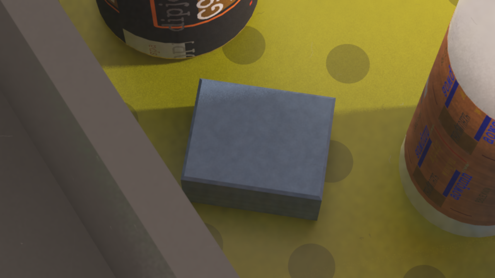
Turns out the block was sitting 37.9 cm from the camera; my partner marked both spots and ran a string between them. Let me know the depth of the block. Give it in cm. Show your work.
Depth = 37.9 cm (your figure)
No estimate is needed, so the answer is 37.9 cm.
